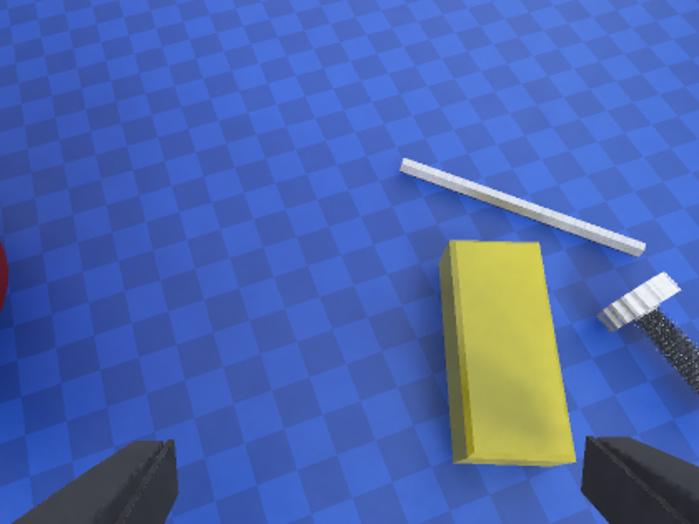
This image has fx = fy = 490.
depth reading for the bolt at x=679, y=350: 4.9in
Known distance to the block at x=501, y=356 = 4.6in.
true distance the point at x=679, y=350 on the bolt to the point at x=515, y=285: 1.6in
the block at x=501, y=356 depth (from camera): 4.6in
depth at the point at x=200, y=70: 7in
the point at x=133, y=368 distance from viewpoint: 5in
